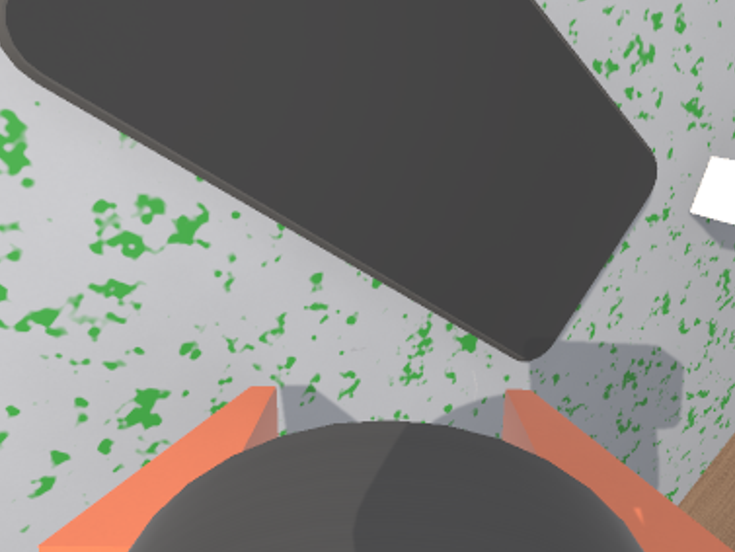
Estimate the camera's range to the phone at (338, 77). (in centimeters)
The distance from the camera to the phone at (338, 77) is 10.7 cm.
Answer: 10.7 cm
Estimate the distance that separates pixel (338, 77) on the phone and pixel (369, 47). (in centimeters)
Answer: ~0.9 cm
